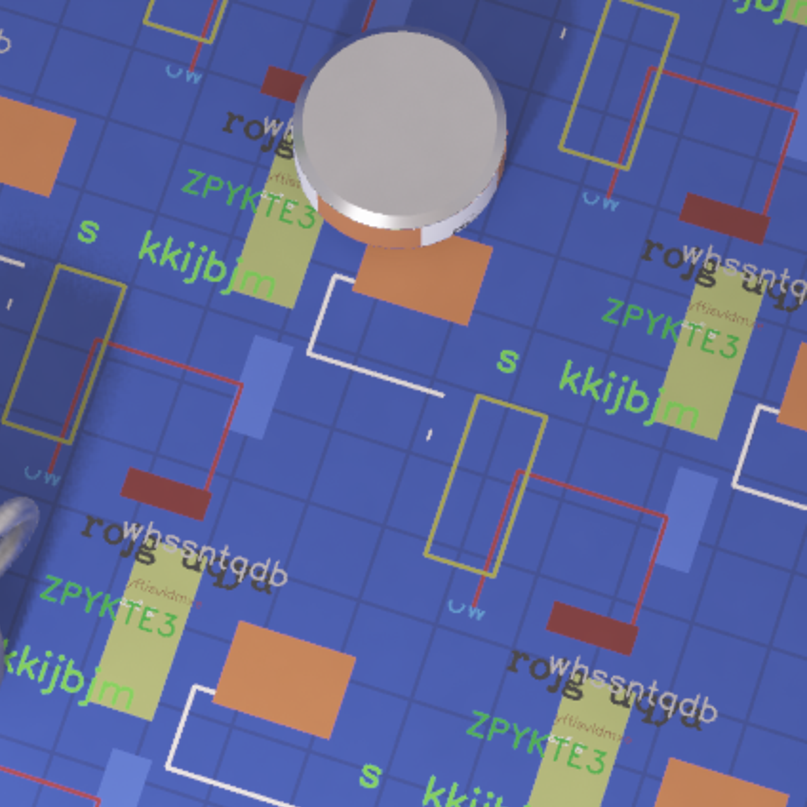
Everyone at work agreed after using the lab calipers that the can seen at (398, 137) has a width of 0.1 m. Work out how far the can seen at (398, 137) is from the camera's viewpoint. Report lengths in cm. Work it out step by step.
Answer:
Physical span = 10.0 cm (your figure)
Edge pixels: (294, 137), (505, 137)
Span in pixels = 505 - 294 = 211 px
Focal length ~ 5020 px
Distance = focal length * physical span / span in pixels = 5020 * 10.0 / 211 = 237.9 cm
